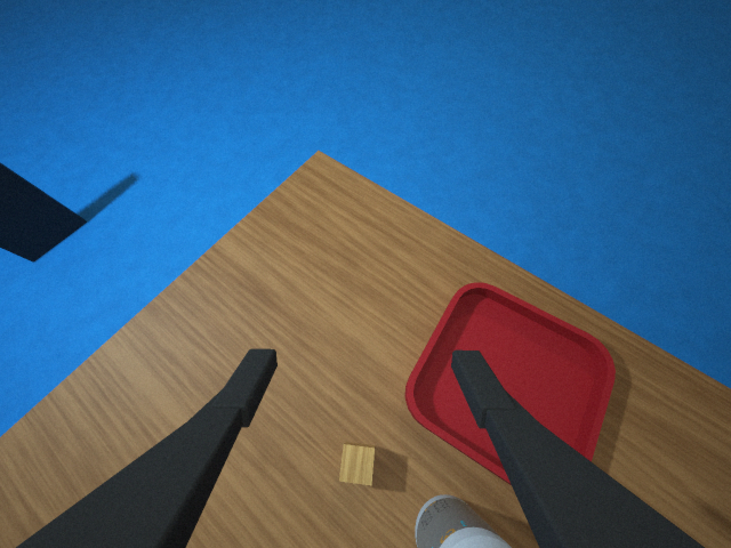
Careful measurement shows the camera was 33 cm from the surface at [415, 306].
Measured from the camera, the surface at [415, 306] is 33 cm away.
